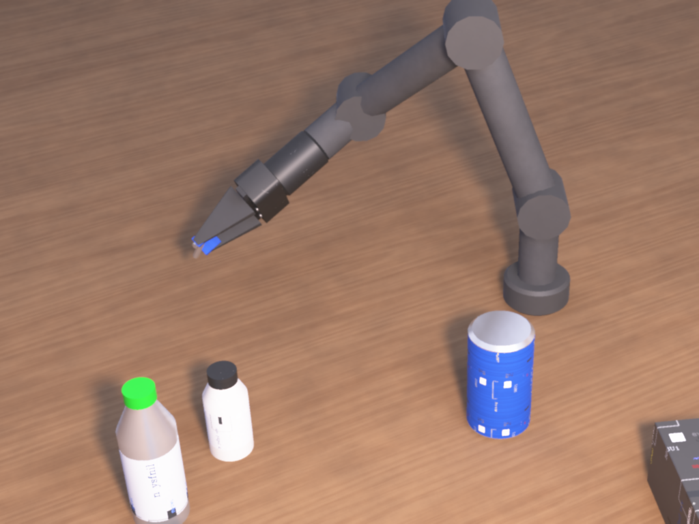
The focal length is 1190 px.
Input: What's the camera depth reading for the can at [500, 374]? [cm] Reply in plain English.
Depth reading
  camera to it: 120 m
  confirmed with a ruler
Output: Roughly 117.2 cm. The 120 m figure must have the wrong number or unit.
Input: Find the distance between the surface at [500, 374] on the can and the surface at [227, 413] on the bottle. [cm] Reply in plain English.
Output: About 27.2 cm apart.
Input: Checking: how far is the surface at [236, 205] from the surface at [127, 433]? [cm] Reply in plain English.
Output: It comes to 36.5 cm.
